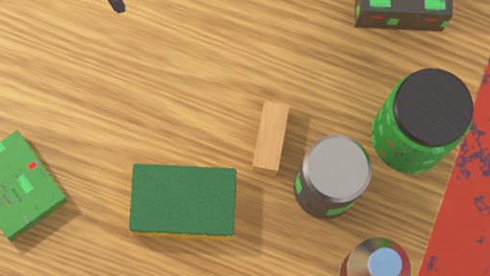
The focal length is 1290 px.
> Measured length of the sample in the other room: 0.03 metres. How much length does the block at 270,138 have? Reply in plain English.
The span of the block at 270,138 along its longest direction is 0.07 metres.
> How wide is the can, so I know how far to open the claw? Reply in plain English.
The can measures 0.06 metres across.
